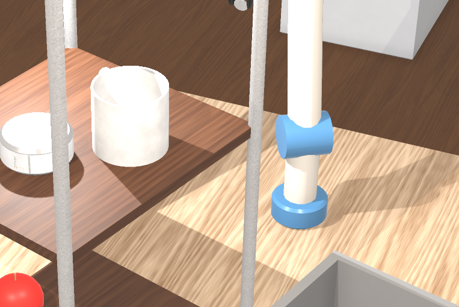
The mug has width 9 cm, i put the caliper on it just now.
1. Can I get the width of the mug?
9 cm
